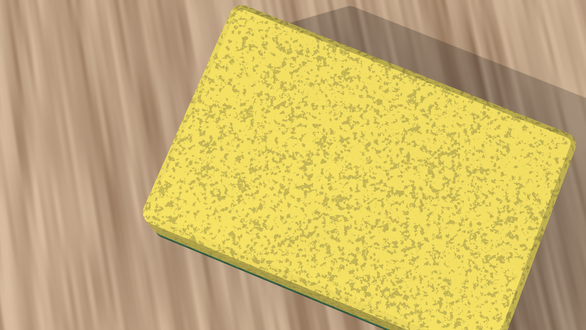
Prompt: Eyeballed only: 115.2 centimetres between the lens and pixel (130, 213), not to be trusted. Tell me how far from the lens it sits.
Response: 37 centimetres

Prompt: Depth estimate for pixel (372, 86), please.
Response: 34.4 centimetres

